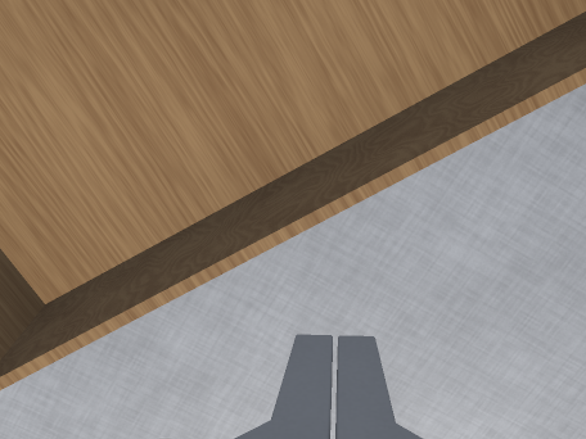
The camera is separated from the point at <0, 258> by 289 millimetres.
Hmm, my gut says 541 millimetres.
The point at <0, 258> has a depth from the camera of 289 millimetres.
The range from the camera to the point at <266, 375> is 310 millimetres.
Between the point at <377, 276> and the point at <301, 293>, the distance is 32 millimetres.
